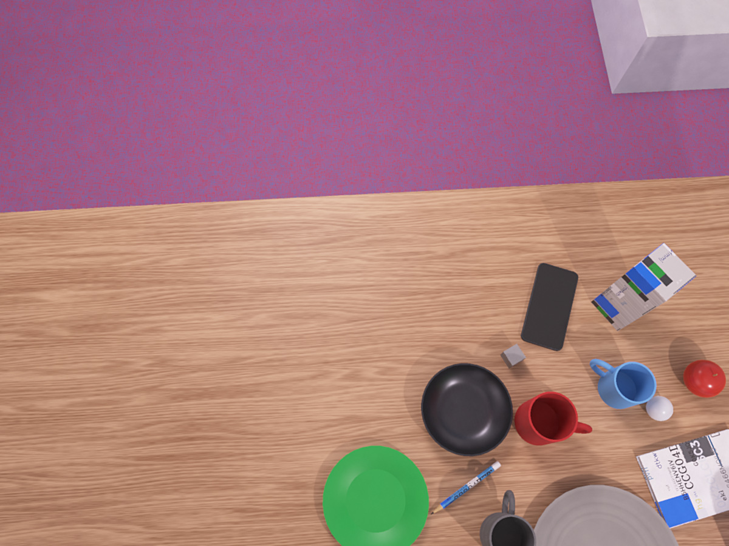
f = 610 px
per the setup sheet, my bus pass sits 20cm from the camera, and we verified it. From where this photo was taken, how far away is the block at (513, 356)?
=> about 108.9cm
